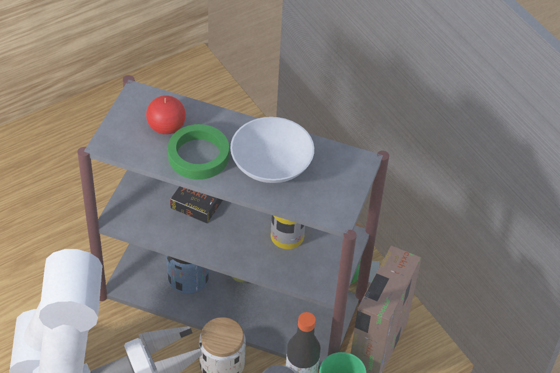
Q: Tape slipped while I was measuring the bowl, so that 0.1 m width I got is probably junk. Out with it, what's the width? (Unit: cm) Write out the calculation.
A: Depth: about 210.3 cm
Edge pixels: (230, 150), (314, 150)
Size in pixels = 314 - 230 = 84 px
Focal length: about 1240 px
Actual size = depth * size in pixels / focal length = 210.3 * 84 / 1240 = 14.2 cm
